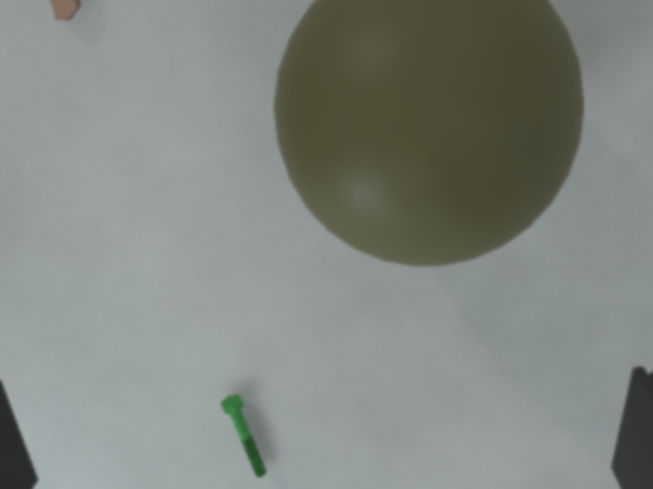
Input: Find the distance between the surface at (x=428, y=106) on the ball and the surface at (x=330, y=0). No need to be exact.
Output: 3 cm.
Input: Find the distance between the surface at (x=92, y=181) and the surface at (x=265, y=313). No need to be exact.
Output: 6 cm.
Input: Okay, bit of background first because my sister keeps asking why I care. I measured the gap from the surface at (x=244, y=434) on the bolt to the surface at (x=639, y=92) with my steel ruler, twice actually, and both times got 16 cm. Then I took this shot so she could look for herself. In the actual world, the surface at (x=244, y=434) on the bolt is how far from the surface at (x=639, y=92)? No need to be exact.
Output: 16 cm.
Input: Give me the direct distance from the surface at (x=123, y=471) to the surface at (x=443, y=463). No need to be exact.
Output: 12 cm.
